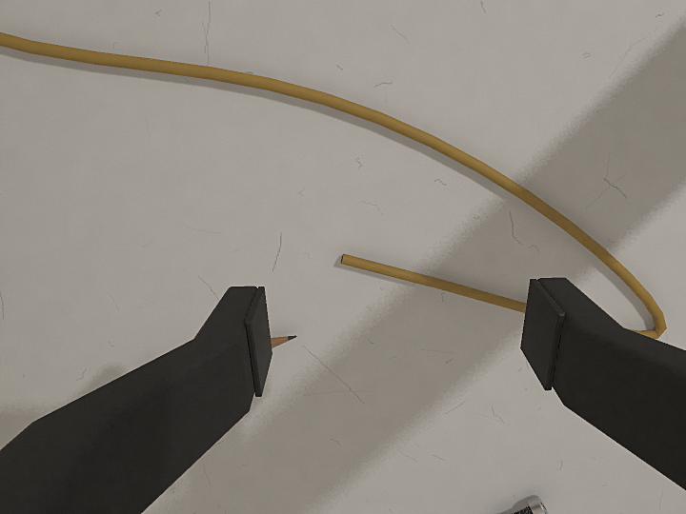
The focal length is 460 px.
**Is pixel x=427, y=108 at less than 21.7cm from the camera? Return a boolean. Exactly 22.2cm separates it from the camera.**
False

